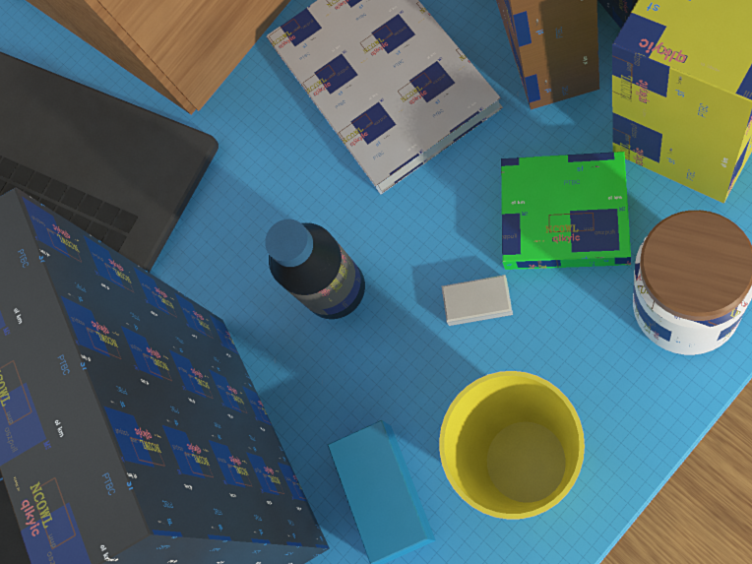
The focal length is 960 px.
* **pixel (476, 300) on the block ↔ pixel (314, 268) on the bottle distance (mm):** 130
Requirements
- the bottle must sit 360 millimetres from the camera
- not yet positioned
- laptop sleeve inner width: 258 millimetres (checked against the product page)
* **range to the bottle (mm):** 661
